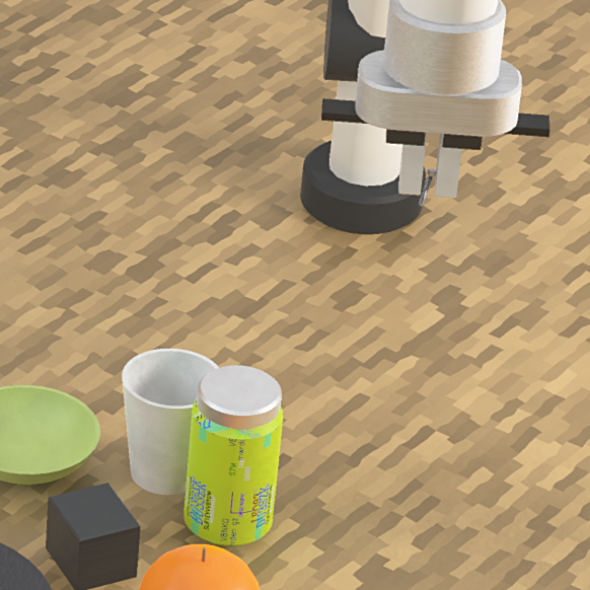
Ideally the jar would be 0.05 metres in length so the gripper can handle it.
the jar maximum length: 0.13 metres.
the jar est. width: 0.06 metres.
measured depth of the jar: 2.29 metres.
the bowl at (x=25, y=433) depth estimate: 2.43 metres.
